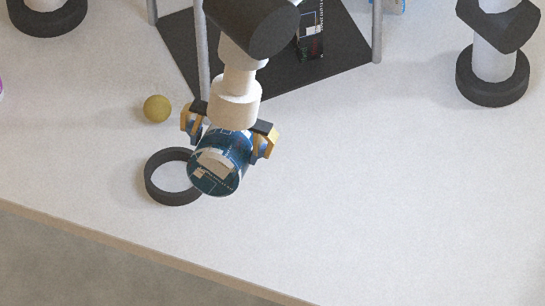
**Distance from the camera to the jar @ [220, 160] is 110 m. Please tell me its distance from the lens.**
I think there's been a mix-up: it looks like 2.79 m, not 110 m.

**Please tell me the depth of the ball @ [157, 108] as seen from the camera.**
roughly 3.18 m

